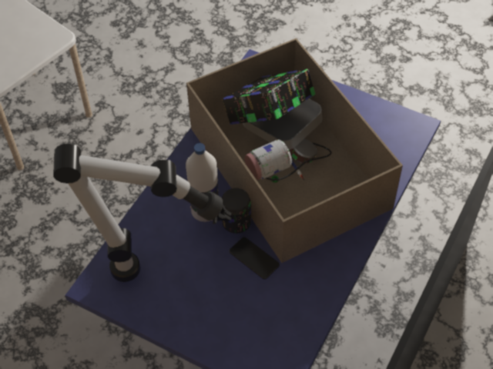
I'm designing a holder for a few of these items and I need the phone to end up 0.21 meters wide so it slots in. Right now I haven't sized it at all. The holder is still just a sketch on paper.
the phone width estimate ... 0.07 meters
